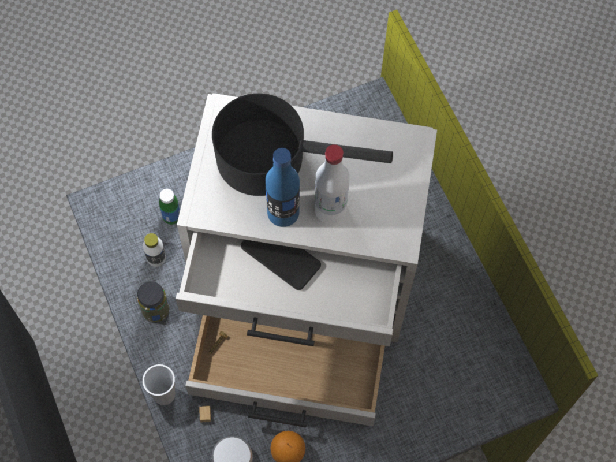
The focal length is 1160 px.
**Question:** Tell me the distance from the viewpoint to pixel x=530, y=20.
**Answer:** about 385 cm

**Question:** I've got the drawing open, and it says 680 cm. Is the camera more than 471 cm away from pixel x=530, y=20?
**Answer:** yep

